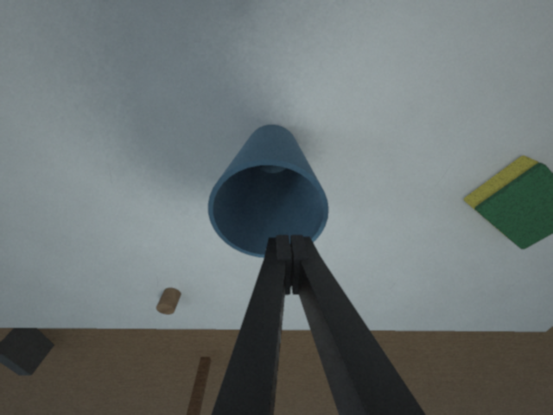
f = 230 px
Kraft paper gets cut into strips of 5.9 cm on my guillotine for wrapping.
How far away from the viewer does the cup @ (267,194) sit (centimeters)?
Its depth is about 20.8 cm.
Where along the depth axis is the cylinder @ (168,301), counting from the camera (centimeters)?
The camera is 32.9 cm from the cylinder @ (168,301).
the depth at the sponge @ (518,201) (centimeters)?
Roughly 23 cm from the viewpoint.
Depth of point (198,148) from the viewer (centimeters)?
About 22.6 cm.
